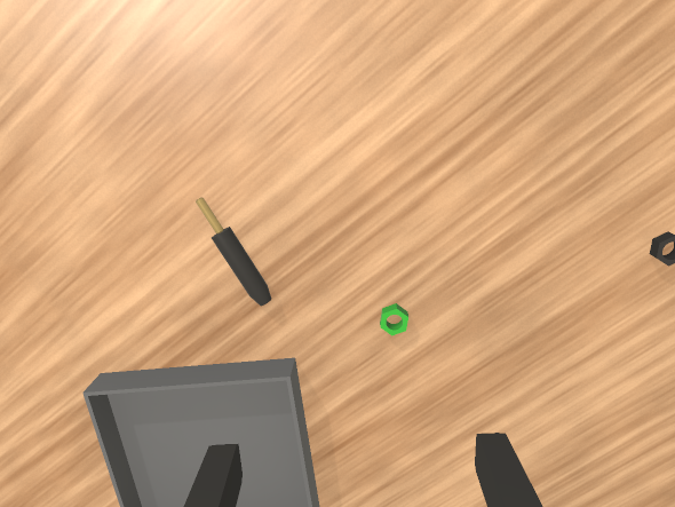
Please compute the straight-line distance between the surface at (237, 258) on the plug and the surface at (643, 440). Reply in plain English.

It comes to 23.4 centimeters.

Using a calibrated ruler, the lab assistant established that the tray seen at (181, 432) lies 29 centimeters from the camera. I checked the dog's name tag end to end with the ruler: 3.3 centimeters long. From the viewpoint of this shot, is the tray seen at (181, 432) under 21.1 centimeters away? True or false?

false

